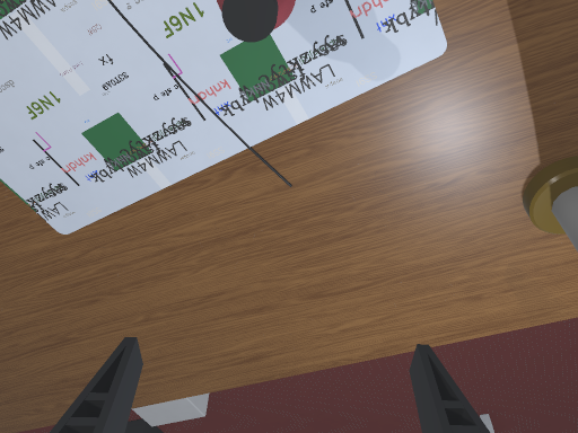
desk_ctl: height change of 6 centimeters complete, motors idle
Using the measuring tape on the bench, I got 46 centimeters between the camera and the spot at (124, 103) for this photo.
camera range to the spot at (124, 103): 46 centimeters.
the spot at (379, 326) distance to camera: 67.3 centimeters.
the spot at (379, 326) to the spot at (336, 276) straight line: 12 centimeters.
